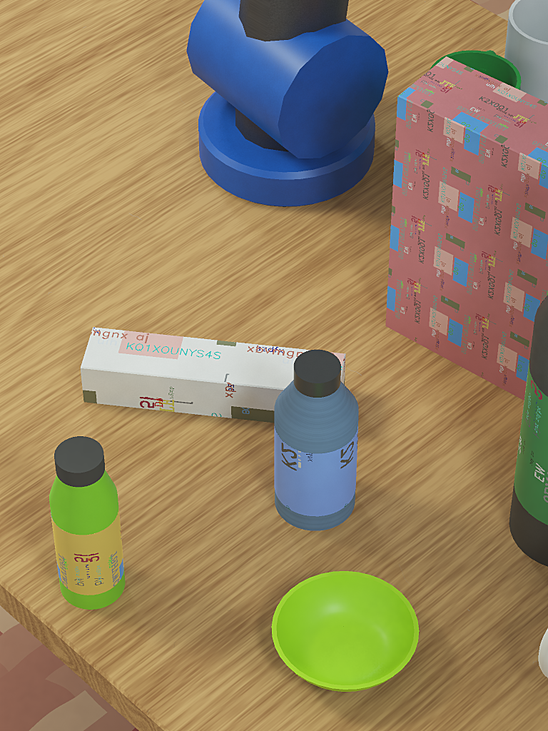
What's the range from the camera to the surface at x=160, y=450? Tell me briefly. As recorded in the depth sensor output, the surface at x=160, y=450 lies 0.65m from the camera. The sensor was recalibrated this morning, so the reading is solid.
That's 0.65m.

